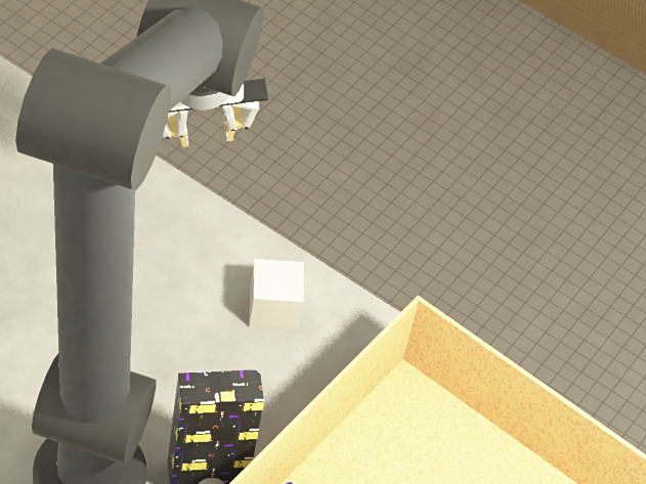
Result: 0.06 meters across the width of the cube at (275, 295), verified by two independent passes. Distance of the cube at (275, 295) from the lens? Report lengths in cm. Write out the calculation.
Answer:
True size = 6.0 cm, as given
Edge pixels: (249, 293), (302, 296)
Apparent size = √((302 − 249)² + (296 − 293)²) = 53 px
Focal length ≈ 2070 px
Distance = focal length × true size / apparent size = 2070 × 6.0 / 53 = 234.3 cm
